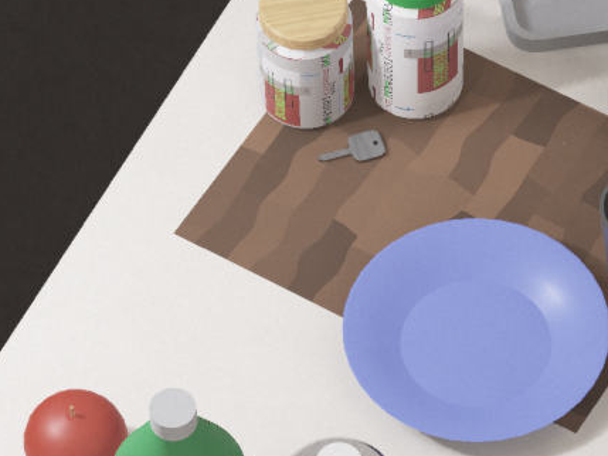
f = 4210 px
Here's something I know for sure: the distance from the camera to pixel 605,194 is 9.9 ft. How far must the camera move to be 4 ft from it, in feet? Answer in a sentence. That comes to 5.9 ft.
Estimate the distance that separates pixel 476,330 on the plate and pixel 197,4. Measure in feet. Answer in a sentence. Taking depth into account, pixel 476,330 on the plate and pixel 197,4 are 3.2 ft apart.
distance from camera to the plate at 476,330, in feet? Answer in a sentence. In camera coordinates, the plate at 476,330 has a depth of 10 ft.
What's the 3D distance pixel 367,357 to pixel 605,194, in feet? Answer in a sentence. In the real scene, pixel 367,357 and pixel 605,194 are separated by 0.7 ft, point to point.
